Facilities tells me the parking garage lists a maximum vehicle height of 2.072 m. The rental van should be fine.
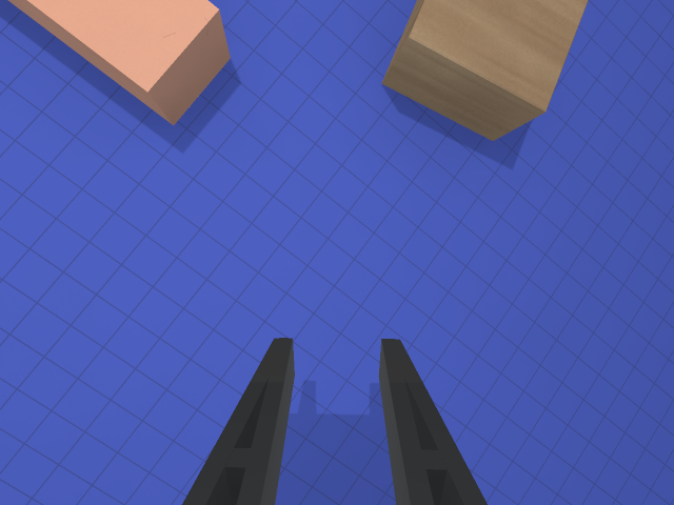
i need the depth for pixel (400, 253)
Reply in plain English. The depth is 0.142 m.
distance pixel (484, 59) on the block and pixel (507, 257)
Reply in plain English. About 0.077 m.
